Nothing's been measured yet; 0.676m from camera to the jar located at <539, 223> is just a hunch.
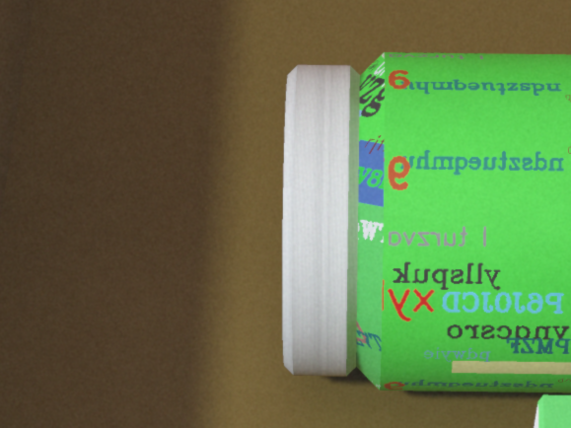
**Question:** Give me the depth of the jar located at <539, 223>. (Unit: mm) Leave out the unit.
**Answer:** 570

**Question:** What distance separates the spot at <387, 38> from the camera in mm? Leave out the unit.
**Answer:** 713

